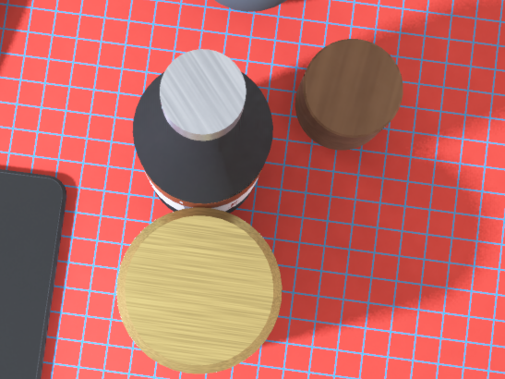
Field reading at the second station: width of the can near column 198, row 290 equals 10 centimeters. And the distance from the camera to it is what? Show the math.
True size ≈ 10.0 cm (from the question)
Edges: (141, 349), (257, 232)
Size in the image = √((257 - 141)² + (349 - 232)²) = 165 px
Focal length ≈ 1160 px
Depth = focal length · true size / size in the image = 1160 · 10.0 / 165 = 70.3 cm
